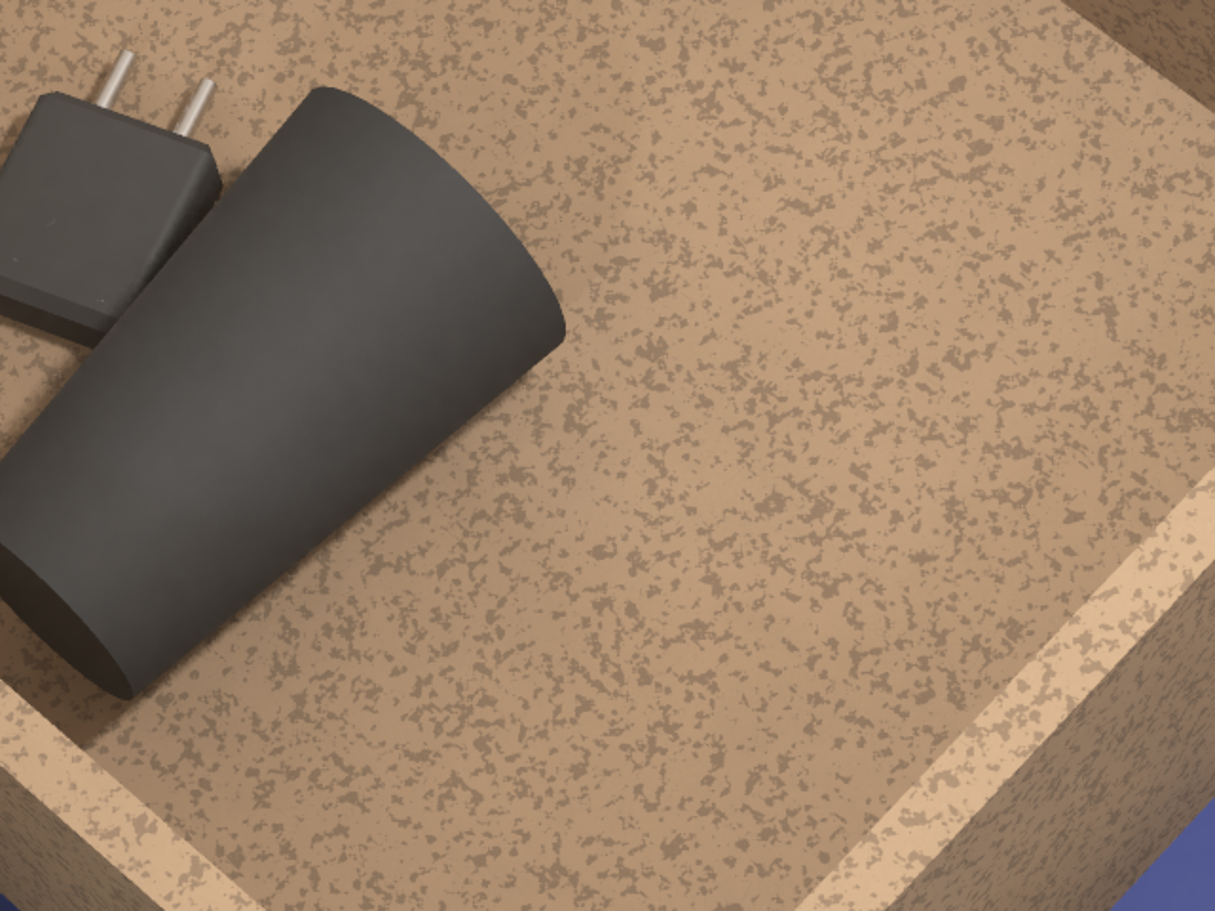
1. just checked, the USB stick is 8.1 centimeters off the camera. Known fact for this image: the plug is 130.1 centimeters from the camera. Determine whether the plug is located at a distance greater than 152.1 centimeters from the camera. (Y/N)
N
